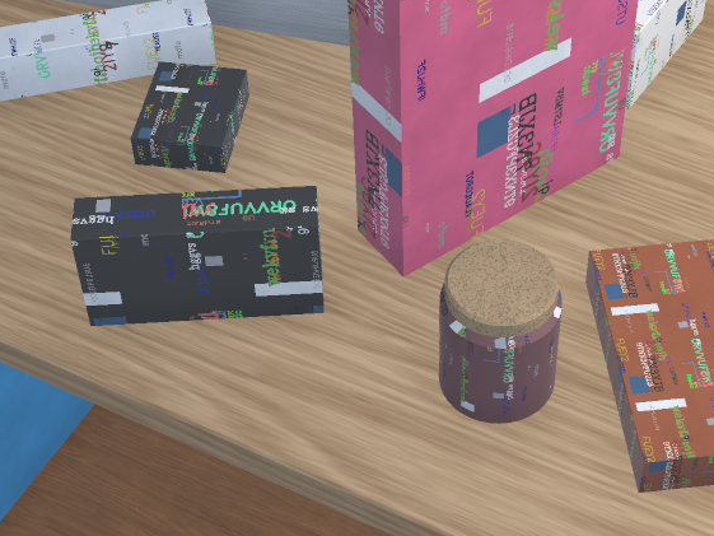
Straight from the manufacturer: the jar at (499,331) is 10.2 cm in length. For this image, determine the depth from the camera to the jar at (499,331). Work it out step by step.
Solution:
Physical span = 10.2 cm (your figure)
Opposite edges: (500, 239), (500, 423)
Span in the image = 423 − 239 = 184 px
Focal length ≈ 1640 px
Depth = focal length × physical span / span in the image = 1640 × 10.2 / 184 = 90.9 cm
